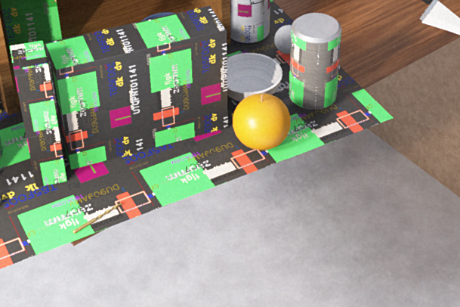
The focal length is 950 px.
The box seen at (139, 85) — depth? around 117.6 cm
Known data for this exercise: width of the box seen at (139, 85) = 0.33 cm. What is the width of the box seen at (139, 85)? It looks closer to 22.1 cm, so I'd double-check that 0.33 cm.
